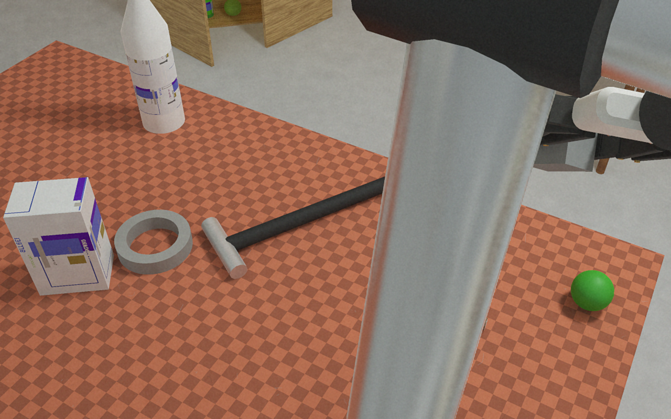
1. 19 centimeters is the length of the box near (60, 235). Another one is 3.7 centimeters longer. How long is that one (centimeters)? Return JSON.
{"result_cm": 22.7}
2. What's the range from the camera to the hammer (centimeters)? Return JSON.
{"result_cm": 117}
